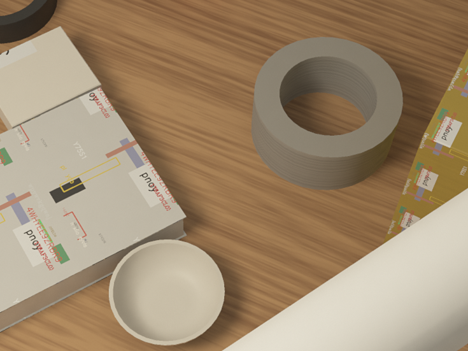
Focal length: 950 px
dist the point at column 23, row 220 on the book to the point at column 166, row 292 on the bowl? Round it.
12 centimeters
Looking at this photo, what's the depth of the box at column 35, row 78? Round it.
78 centimeters
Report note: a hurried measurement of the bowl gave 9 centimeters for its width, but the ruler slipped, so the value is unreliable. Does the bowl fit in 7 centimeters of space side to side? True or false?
False
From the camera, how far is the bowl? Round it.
71 centimeters
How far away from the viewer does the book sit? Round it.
71 centimeters
